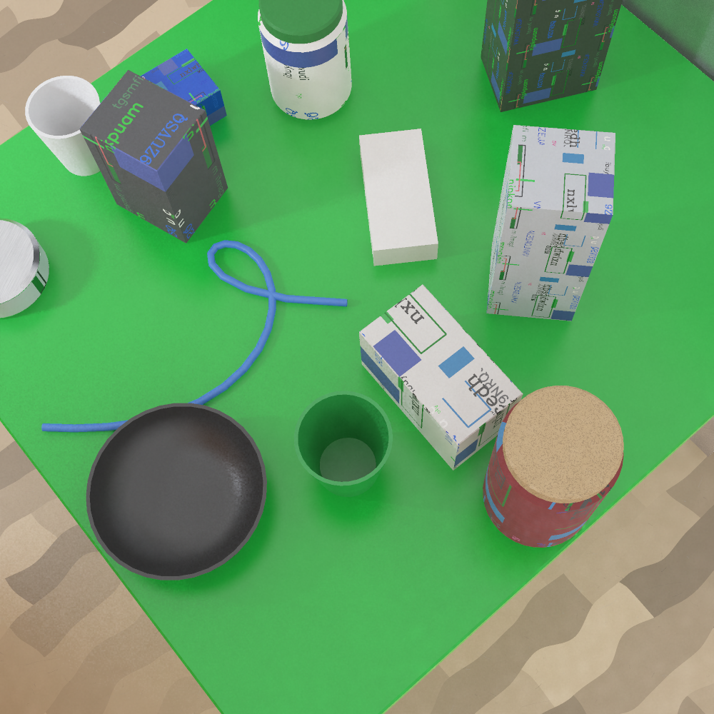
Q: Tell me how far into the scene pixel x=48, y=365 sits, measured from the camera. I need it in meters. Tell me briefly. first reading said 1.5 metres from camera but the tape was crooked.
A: Somewhere near 0.907 metres.
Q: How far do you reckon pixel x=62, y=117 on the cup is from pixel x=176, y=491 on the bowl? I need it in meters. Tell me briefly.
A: Around 0.365 metres, point to point.
